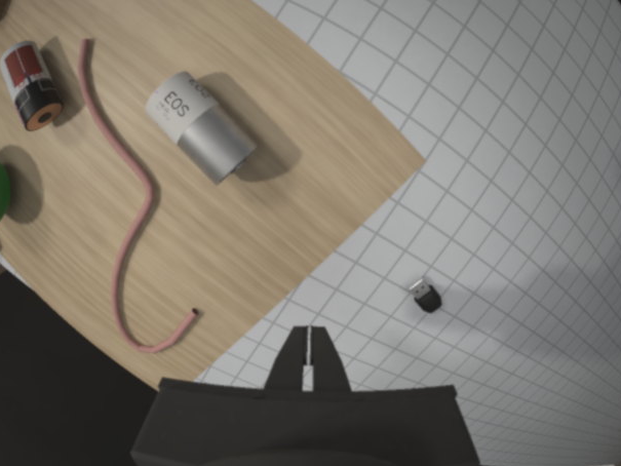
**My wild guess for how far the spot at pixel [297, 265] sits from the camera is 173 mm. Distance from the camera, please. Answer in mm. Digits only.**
215

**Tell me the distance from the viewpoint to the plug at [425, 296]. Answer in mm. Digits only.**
214

